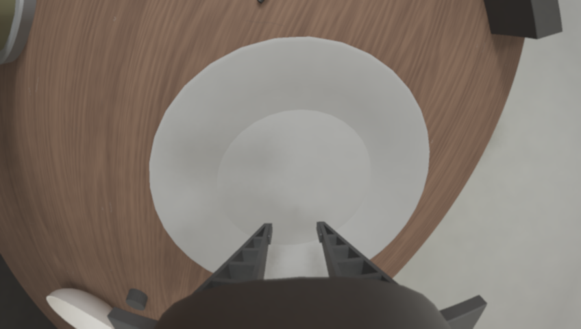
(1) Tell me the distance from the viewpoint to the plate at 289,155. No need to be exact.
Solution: 16 centimetres
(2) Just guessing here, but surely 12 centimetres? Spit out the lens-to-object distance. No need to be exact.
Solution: 16 centimetres
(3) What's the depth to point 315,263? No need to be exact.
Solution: 21 centimetres
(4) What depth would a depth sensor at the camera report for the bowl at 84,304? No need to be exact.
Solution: 18 centimetres
